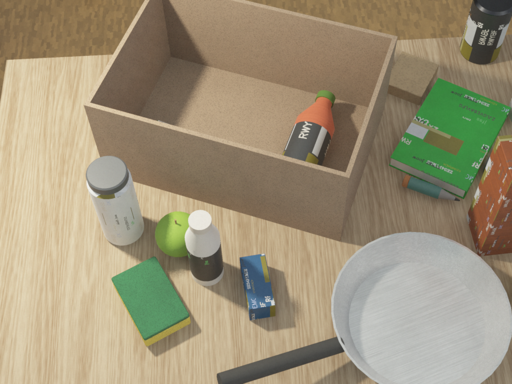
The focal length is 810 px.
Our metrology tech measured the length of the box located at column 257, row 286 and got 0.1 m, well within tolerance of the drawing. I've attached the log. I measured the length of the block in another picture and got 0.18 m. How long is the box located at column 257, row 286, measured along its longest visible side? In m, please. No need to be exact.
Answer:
0.1 m
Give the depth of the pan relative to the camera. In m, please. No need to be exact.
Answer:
around 1.27 m
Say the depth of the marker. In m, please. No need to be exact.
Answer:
around 1.38 m
